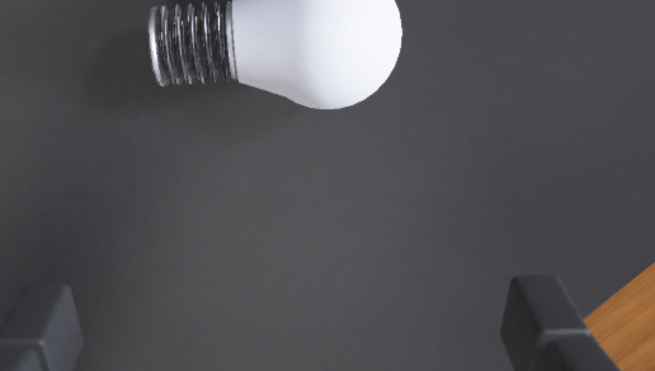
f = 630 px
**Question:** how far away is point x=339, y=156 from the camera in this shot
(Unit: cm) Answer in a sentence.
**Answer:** In camera coordinates, point x=339, y=156 has a depth of 25.5 centimeters.

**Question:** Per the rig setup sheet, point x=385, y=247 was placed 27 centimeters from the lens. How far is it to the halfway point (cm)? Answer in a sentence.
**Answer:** That would be 13.5 centimeters.

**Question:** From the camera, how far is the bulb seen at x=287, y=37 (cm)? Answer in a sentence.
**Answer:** The bulb seen at x=287, y=37 has a depth from the camera of 17.5 centimeters.

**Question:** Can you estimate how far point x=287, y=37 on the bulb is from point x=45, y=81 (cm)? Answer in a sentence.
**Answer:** Measured point to point, point x=287, y=37 on the bulb and point x=45, y=81 are 9.7 centimeters apart.

